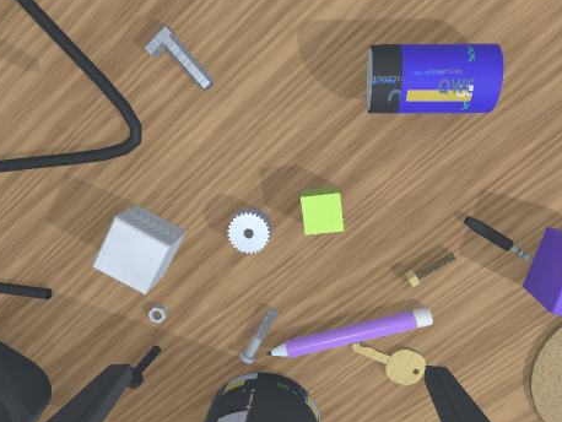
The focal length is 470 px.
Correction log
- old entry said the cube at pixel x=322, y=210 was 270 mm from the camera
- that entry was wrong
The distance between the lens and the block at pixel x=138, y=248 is 253 mm.
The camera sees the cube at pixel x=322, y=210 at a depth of 250 mm.
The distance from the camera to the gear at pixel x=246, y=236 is 267 mm.
